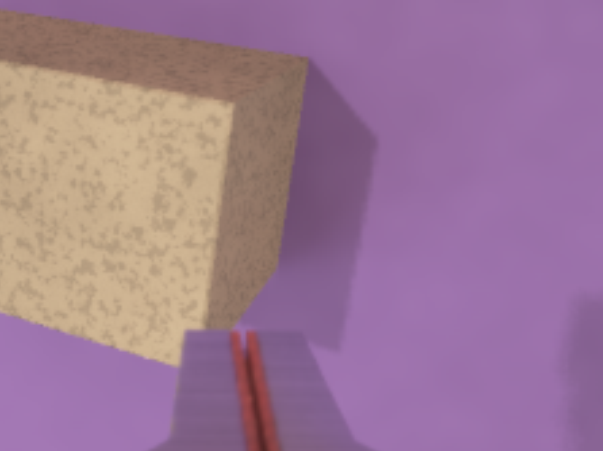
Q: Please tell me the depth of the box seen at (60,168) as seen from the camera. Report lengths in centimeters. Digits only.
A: 20.4
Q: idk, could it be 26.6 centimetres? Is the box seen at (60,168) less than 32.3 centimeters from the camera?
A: Yes
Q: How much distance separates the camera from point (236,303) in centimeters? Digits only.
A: 23.5
